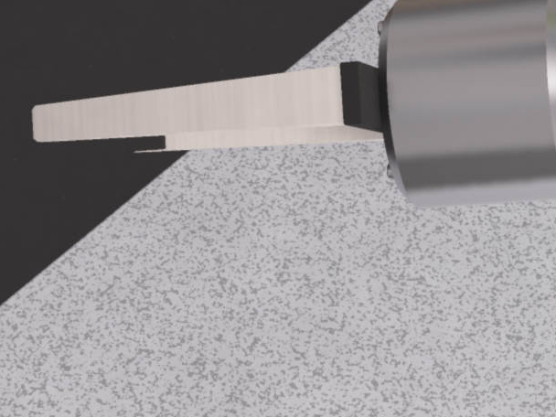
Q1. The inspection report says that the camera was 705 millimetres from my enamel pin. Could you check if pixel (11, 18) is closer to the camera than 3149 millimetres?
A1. Yes.

